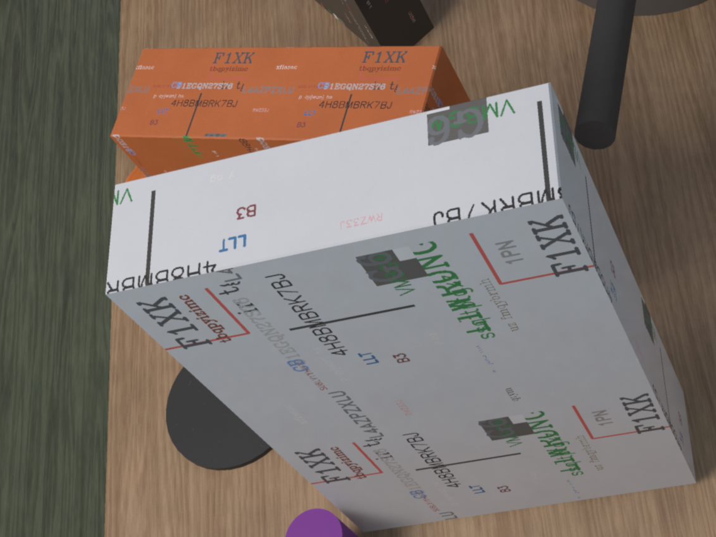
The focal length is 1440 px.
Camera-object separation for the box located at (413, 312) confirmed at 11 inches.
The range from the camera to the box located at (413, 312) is 11 inches.
